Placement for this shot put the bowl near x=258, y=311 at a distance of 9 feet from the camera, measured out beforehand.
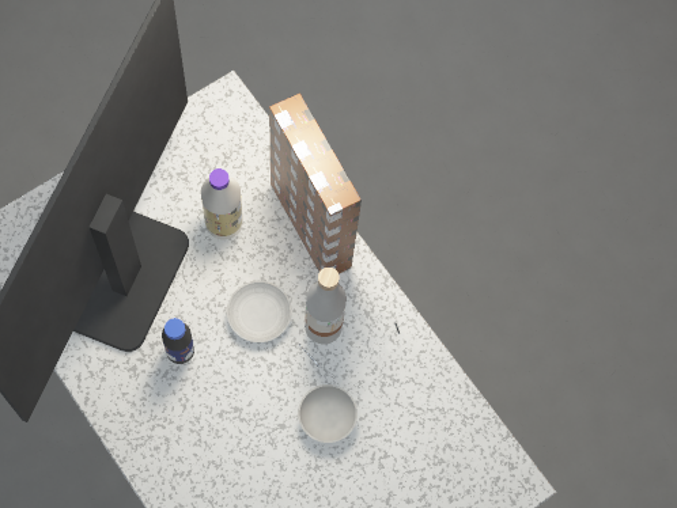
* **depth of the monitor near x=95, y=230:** 7.9 feet.
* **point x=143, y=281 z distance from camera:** 9 feet.
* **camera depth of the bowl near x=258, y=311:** 9 feet.
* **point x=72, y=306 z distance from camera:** 8.2 feet.
